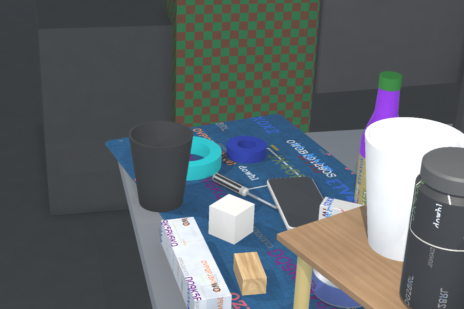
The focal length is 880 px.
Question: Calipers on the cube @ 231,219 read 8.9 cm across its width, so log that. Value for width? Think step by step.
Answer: Actual size = 8.9 cm (as stated)
So the width is 8.9 cm.
